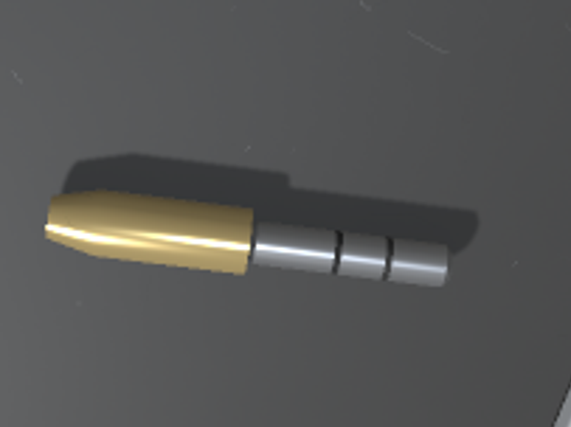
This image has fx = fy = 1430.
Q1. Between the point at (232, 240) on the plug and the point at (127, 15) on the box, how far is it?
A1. 3.5 centimetres

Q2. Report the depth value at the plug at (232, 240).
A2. 20.5 centimetres

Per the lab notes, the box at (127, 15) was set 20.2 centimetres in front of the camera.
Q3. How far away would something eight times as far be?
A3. 161.6 centimetres

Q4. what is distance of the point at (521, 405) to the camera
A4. 22.6 centimetres

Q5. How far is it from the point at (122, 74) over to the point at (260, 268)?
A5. 3.6 centimetres

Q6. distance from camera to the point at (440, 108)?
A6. 20.8 centimetres

